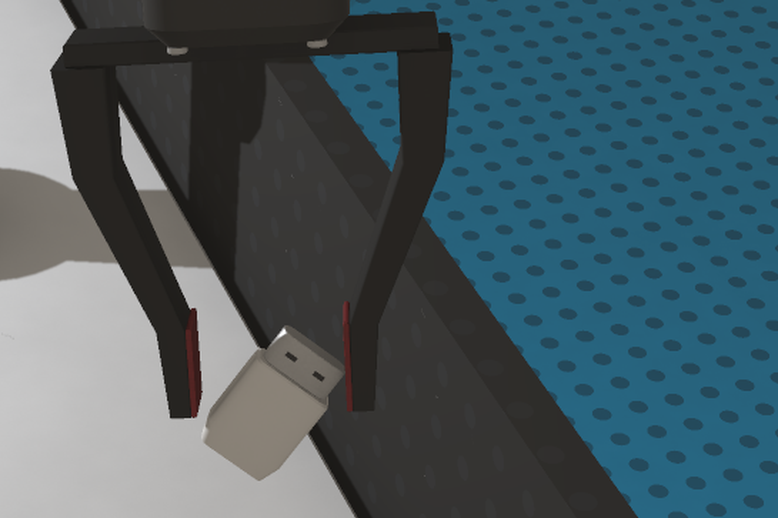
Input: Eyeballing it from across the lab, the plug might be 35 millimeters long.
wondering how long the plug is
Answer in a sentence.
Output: The longest visible dimension of the plug is 40 millimeters.
